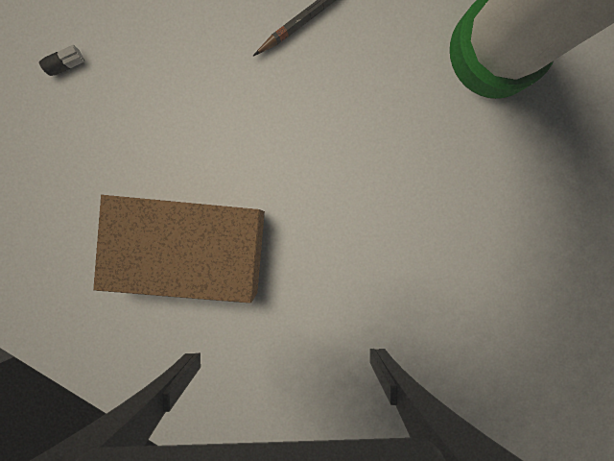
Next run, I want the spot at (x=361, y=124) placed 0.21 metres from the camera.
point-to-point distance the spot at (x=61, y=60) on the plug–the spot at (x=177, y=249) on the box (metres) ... 0.196
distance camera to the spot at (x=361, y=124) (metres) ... 0.255
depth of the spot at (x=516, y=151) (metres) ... 0.261
